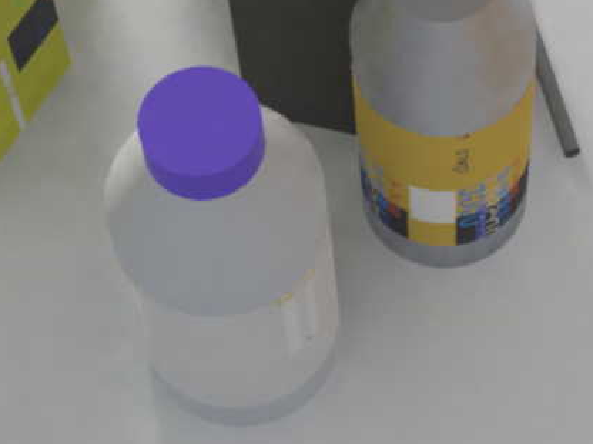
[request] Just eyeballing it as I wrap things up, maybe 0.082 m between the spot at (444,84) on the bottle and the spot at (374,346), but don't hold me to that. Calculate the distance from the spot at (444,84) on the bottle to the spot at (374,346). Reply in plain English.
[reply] It's about 0.11 m.
